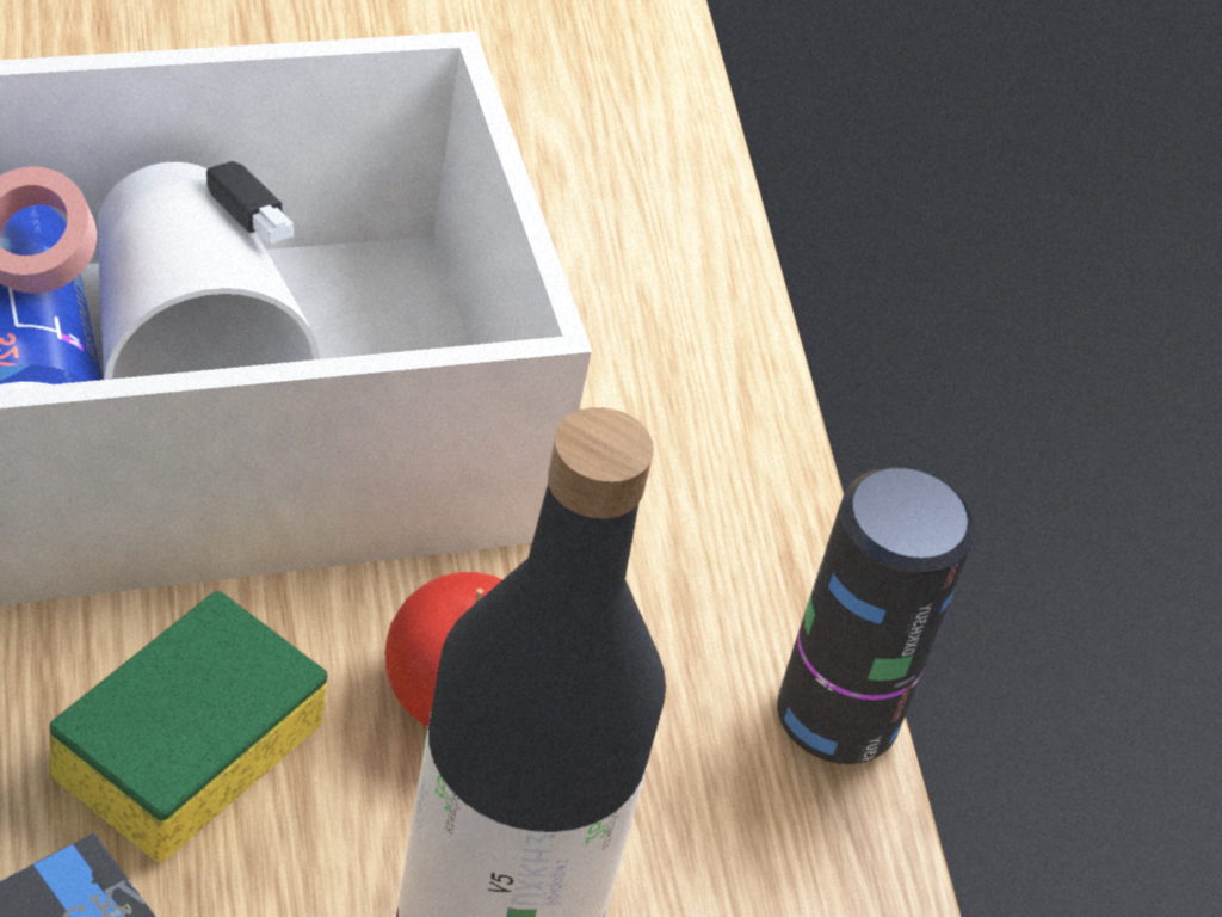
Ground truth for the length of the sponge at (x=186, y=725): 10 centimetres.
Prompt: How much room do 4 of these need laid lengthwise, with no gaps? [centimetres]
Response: 40 centimetres.

